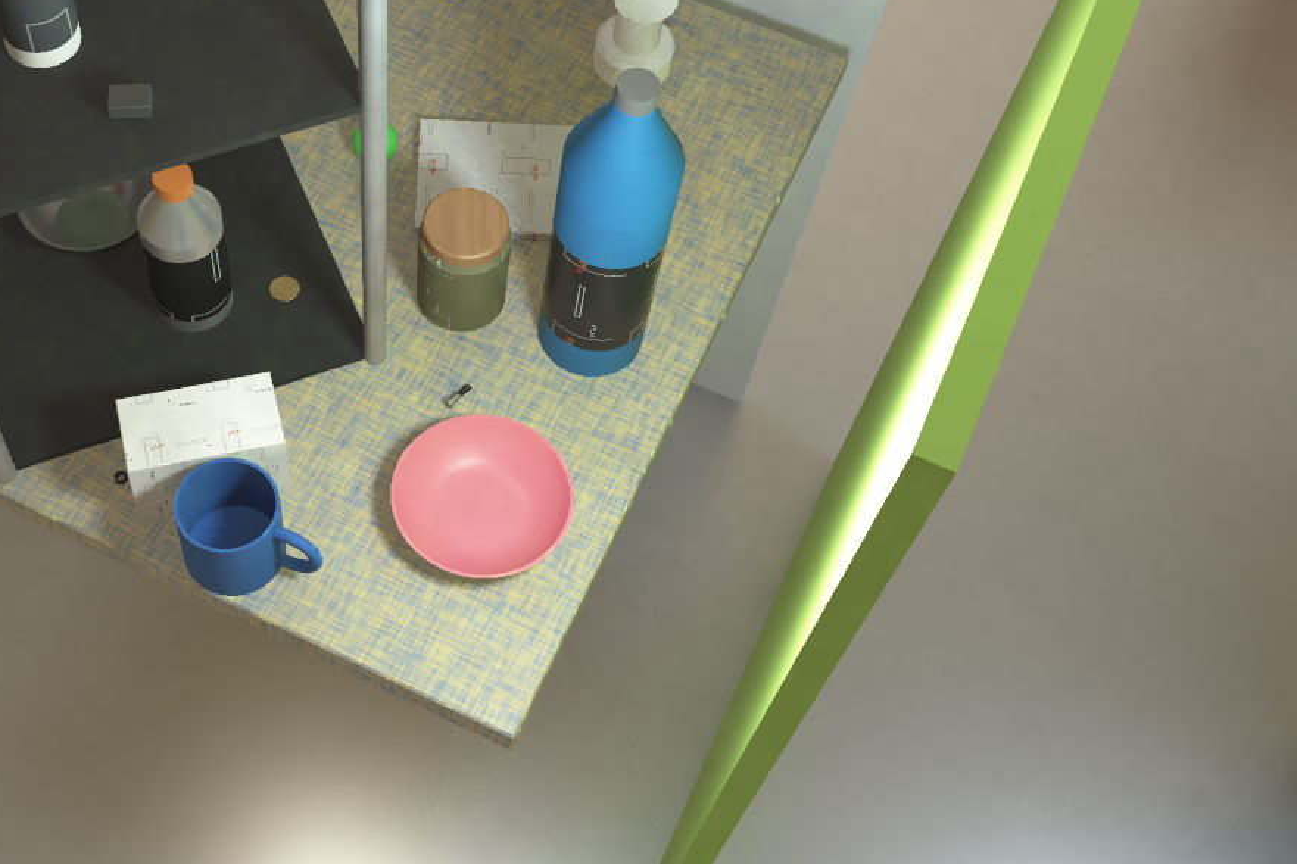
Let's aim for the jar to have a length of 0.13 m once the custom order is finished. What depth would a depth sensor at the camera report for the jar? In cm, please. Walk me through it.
Physical size ≈ 11.8 cm
Opposite edges: (460, 330), (467, 189)
Size in the image = sqrt((467 - 460)^2 + (330 - 189)^2) = 141 px
Focal length ≈ 1720 px
Depth = focal length * physical size / size in the image = 1720 * 11.8 / 141 = 143.9 cm
